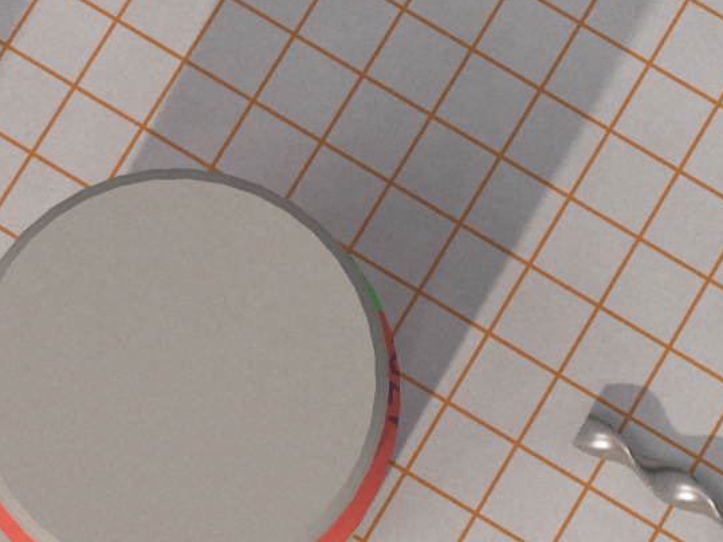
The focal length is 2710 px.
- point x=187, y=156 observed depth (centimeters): 49
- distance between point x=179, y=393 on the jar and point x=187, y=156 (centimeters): 11.6
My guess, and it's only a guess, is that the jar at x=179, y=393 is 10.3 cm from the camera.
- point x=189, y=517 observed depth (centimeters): 37.8
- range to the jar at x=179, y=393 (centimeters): 38
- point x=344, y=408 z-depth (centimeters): 38.1
